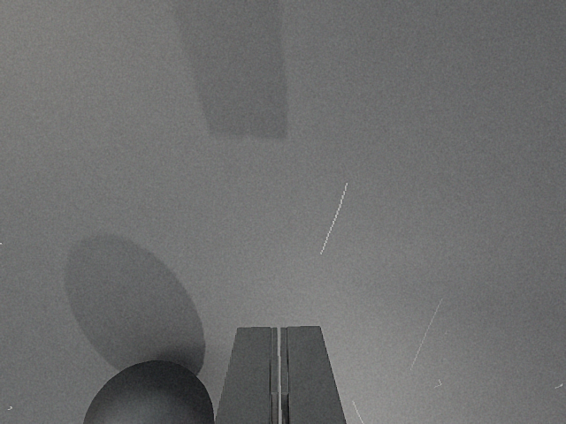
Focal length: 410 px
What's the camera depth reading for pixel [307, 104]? 4.3 inches.
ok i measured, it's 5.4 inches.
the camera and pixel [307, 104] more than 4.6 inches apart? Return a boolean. True
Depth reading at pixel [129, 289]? 6.8 inches.
